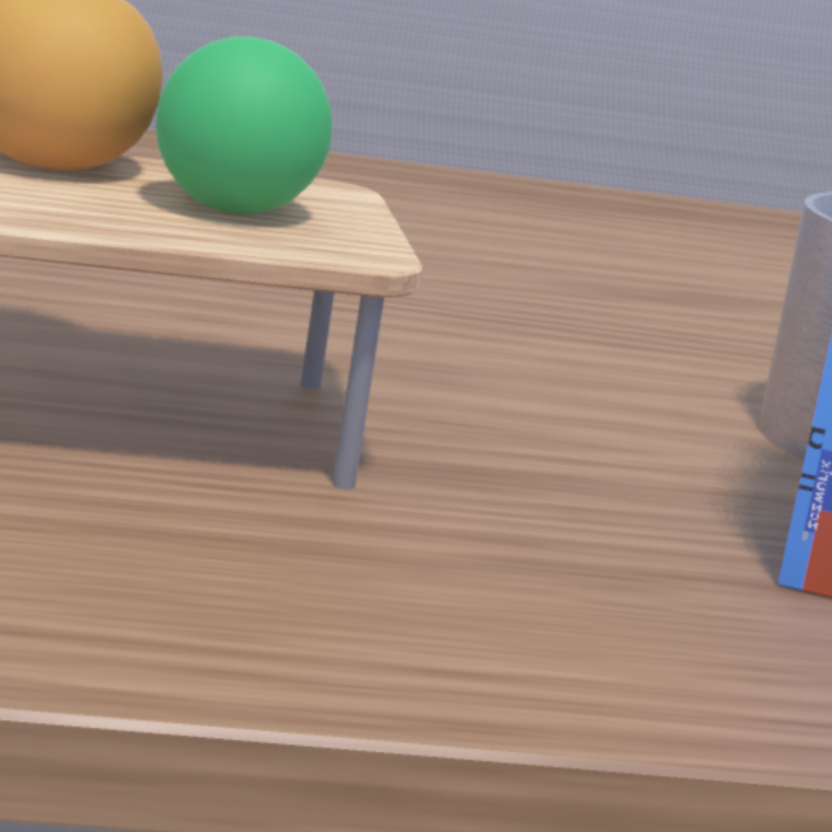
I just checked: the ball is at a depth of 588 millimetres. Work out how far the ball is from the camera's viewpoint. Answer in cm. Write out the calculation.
Distance from the camera = 58.8 cm (your figure)
Answer: 58.8 cm
